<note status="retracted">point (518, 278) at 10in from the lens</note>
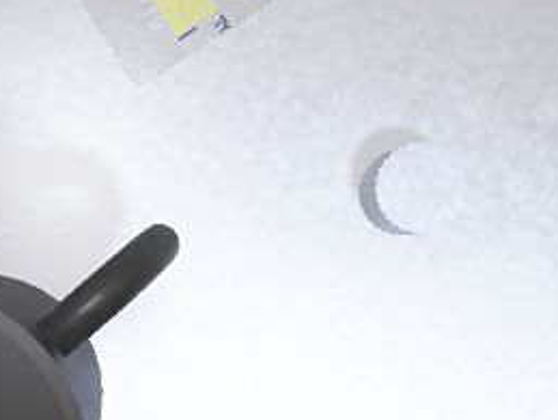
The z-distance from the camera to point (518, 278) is 12in.
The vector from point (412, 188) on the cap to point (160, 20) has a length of 4in.
